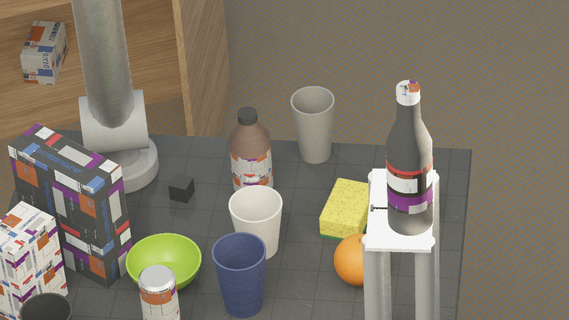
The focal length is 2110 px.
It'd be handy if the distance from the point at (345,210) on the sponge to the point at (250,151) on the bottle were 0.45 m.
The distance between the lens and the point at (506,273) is 4.16 m.
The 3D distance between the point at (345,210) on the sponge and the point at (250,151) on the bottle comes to 0.17 m.
